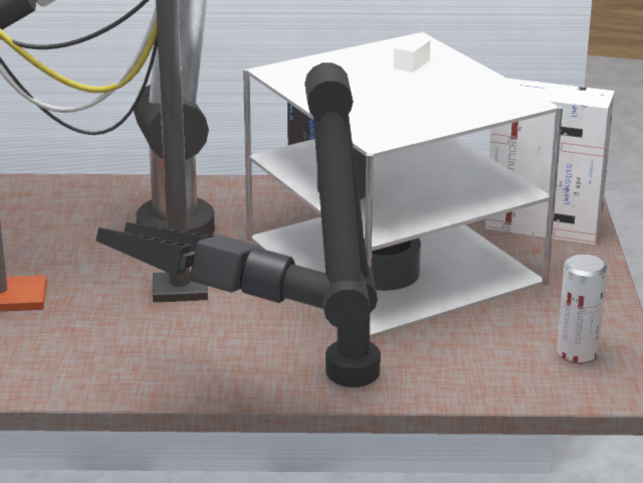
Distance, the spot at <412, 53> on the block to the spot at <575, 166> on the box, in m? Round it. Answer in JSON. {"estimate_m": 0.3}
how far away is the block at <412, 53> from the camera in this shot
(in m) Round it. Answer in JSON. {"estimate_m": 2.1}
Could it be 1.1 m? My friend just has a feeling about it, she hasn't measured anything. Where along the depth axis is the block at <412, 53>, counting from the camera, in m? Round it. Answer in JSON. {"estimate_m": 2.1}
